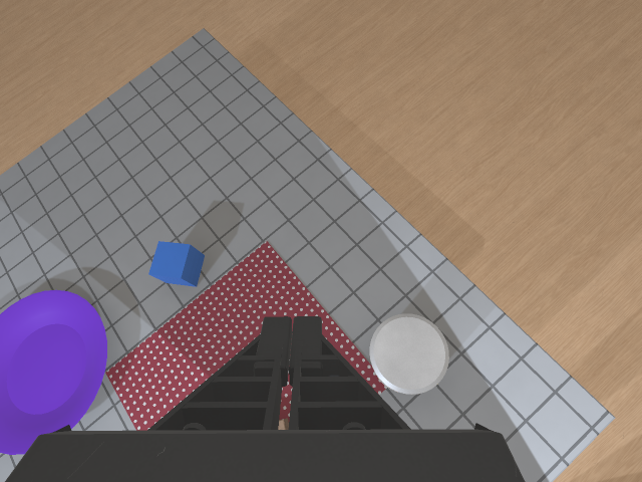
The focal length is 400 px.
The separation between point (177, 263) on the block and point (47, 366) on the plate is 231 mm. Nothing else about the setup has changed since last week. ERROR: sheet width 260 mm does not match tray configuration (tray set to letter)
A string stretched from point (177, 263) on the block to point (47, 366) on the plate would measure 231 mm.
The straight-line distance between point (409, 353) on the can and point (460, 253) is 1056 mm.
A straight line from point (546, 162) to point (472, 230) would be 376 mm long.
